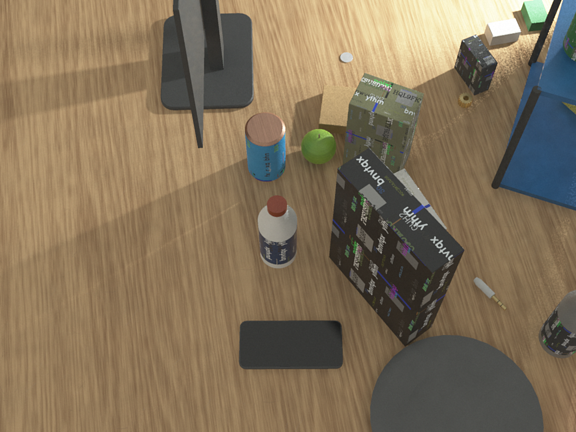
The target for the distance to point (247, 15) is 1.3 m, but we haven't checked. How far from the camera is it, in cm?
Estimated at 160.5 centimetres.
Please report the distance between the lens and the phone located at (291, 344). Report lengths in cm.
The depth is 129.5 centimetres.
